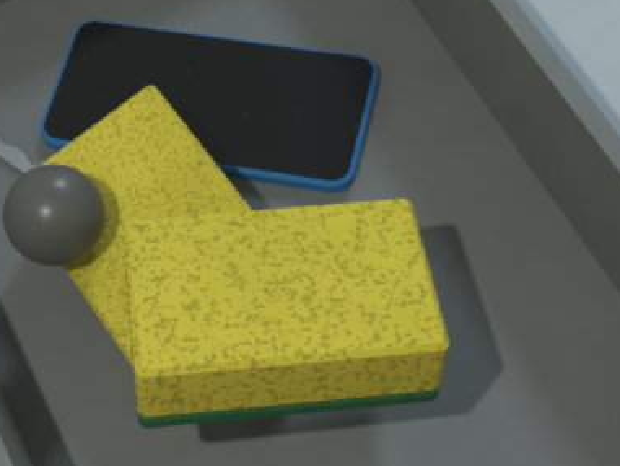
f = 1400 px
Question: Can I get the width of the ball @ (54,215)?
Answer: Something like 38 mm.

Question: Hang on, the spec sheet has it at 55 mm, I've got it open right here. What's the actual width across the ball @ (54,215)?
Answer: It's 55 mm, as stated.

